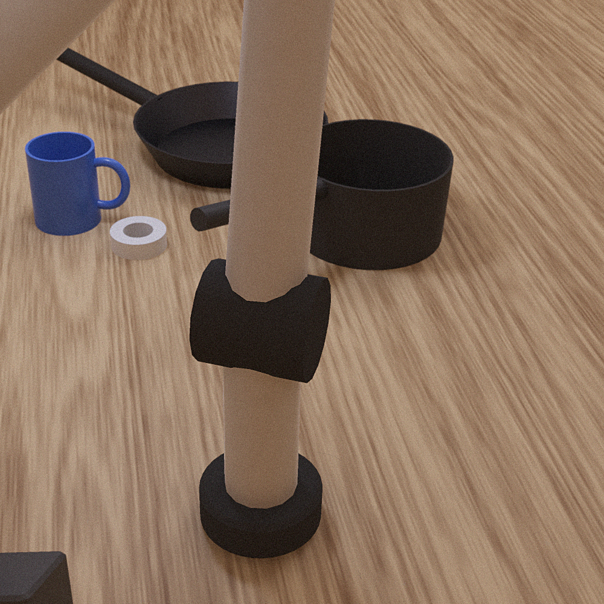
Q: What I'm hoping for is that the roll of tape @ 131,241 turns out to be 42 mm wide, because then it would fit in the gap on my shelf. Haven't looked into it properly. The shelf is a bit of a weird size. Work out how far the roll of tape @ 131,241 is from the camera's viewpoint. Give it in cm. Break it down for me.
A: Actual size ≈ 5.8 cm
Edges: (110, 240), (166, 235)
Size in the image = √((166 − 110)² + (240 − 235)²) = 56 px
Focal length ≈ 1030 px
Distance = focal length × actual size ÷ size in the image = 1030 × 5.8 ÷ 56 = 106.7 cm
